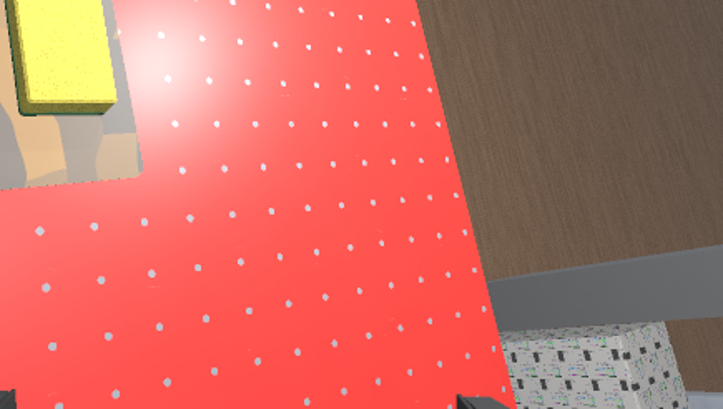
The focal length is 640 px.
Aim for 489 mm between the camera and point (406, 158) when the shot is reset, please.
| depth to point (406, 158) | 675 mm |
